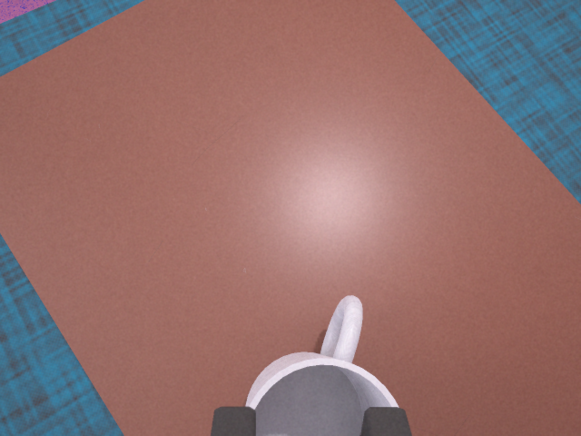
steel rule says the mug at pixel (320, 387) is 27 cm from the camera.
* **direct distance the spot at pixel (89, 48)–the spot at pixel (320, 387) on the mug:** 28.9 cm
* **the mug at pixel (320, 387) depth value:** 27 cm
